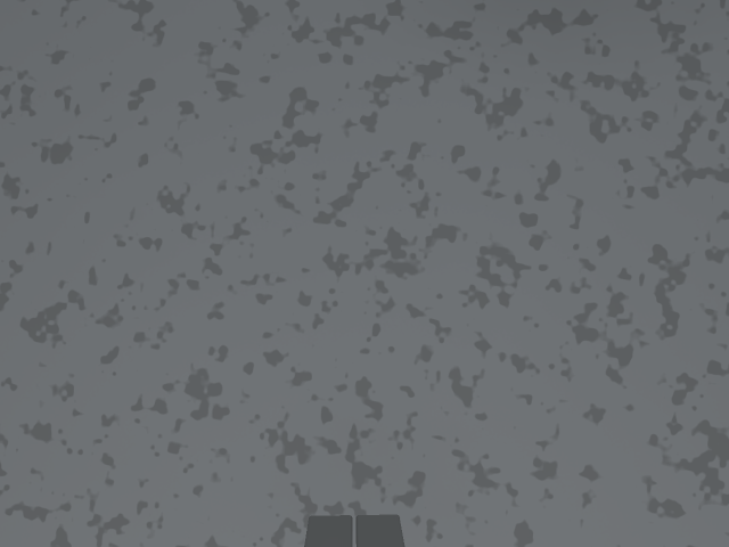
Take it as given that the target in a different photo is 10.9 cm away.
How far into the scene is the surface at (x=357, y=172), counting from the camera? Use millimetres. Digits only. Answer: 177
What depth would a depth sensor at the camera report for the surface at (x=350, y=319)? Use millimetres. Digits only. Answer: 175
